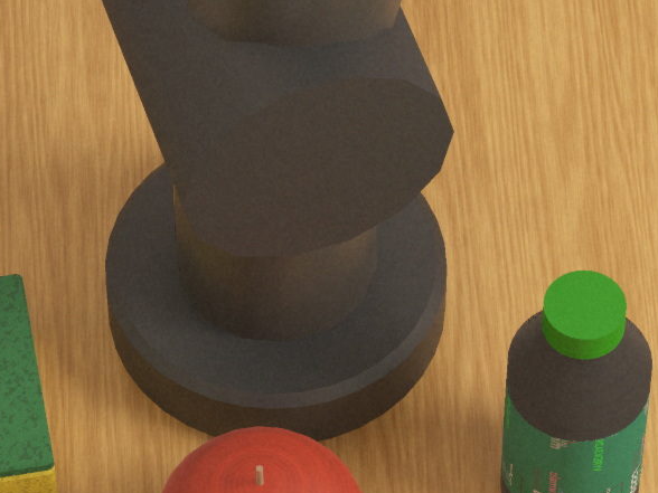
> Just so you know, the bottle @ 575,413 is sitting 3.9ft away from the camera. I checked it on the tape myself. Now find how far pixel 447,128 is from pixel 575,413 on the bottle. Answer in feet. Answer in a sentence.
I get 0.3ft.
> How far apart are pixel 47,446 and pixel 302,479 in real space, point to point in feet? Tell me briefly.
0.3ft
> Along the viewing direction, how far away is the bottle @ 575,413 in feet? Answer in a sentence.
No need to estimate: it's 3.9ft.
